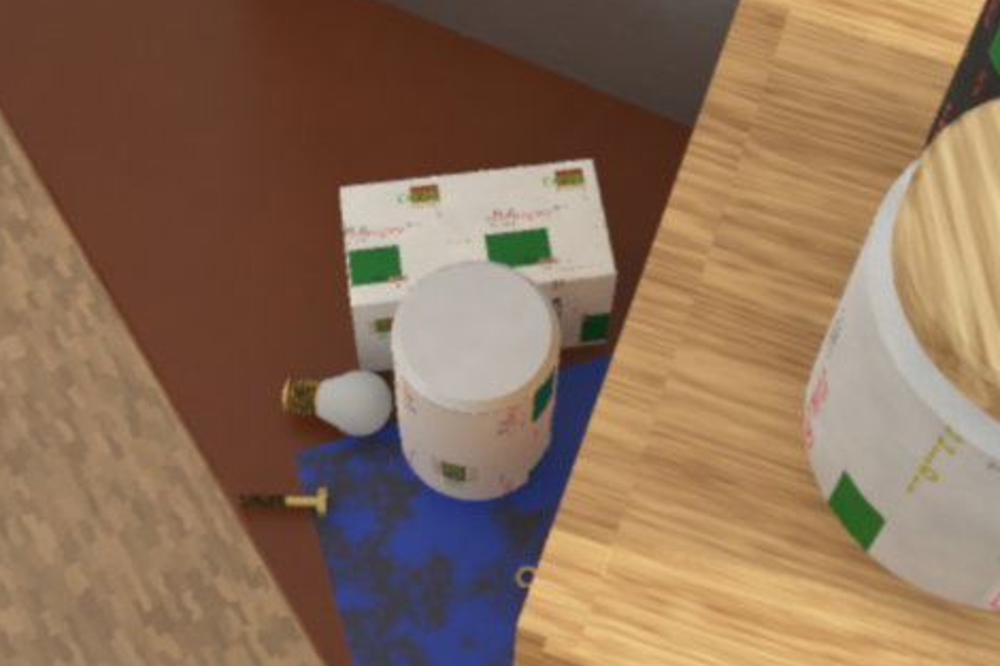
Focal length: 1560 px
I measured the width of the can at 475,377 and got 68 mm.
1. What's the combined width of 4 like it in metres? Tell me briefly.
That would be 0.272 m.
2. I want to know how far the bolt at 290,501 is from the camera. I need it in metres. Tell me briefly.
That's 0.742 m.
